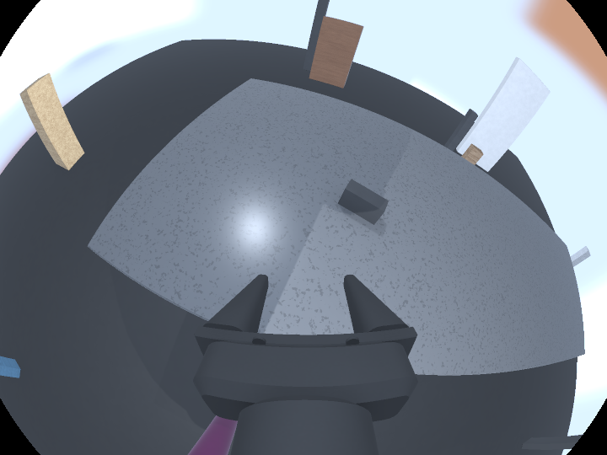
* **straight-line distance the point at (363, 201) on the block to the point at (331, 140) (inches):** 8
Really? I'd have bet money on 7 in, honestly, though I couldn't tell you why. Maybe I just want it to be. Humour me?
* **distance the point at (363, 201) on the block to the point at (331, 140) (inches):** 8
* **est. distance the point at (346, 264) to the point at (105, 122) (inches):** 102
